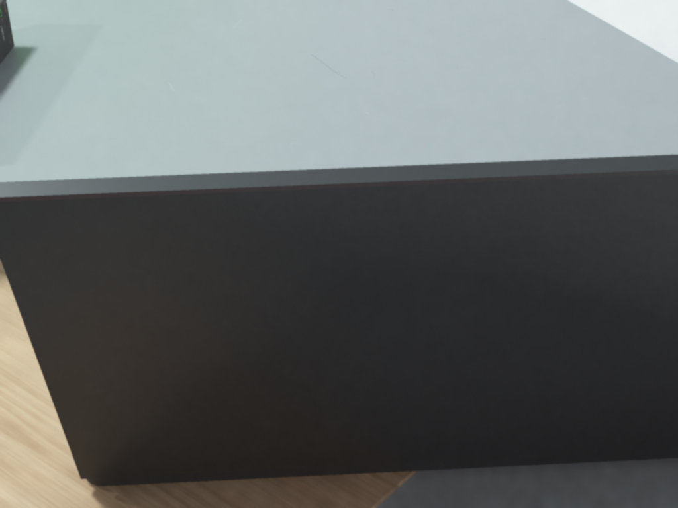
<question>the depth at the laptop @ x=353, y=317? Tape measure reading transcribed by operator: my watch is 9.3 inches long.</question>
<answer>Its depth is about 17.5 inches.</answer>
